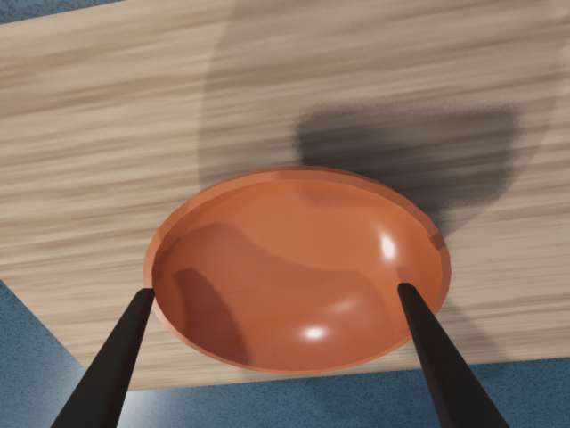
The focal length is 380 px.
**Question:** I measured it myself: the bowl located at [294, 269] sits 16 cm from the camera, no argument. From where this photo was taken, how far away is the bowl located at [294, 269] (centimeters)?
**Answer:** The stated value is 16 cm.

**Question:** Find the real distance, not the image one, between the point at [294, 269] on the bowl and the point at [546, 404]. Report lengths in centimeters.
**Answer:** It comes to 21.6 cm.

